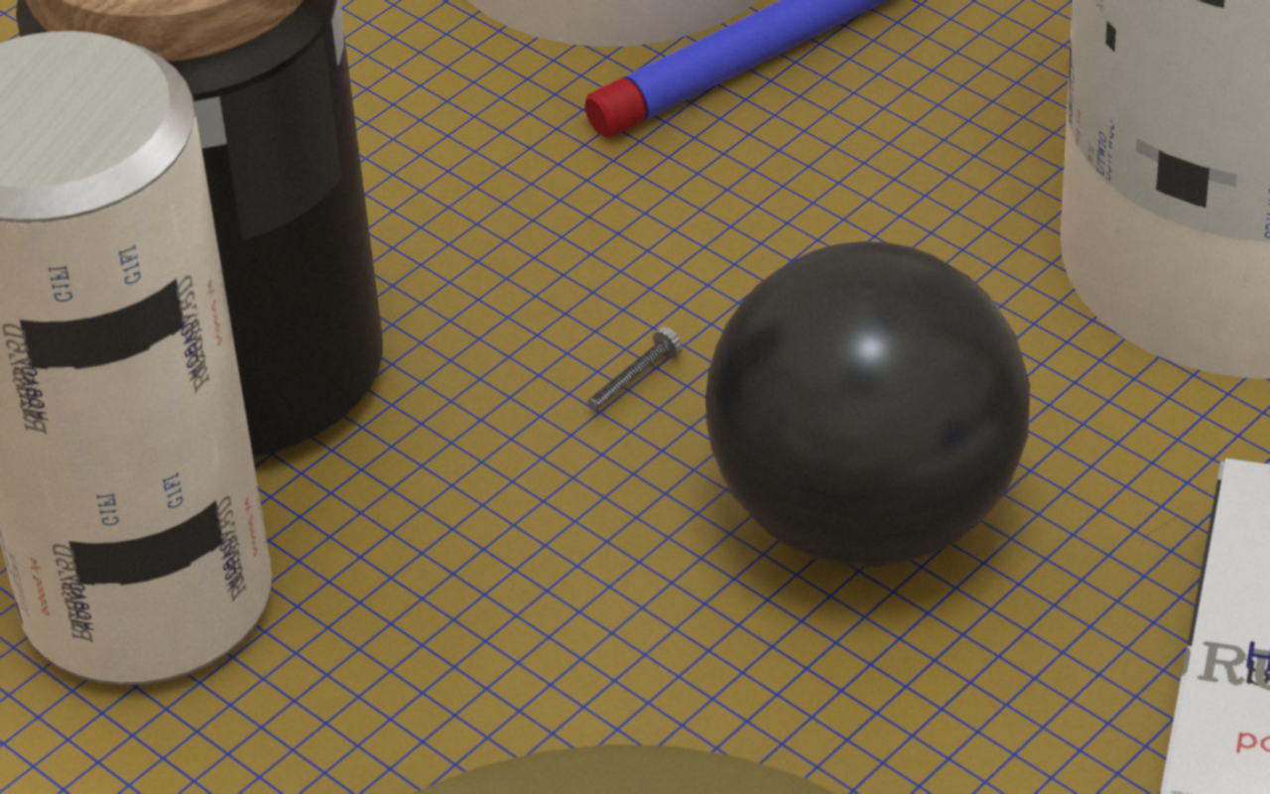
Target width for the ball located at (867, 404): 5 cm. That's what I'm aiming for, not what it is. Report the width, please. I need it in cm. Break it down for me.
Distance from the camera ~ 72.2 cm
Edges: (705, 403), (1029, 403)
Size in the image = 1029 - 705 = 324 px
Focal length ~ 3570 px
Actual size = distance from the camera * size in the image / focal length = 72.2 * 324 / 3570 = 6.6 cm
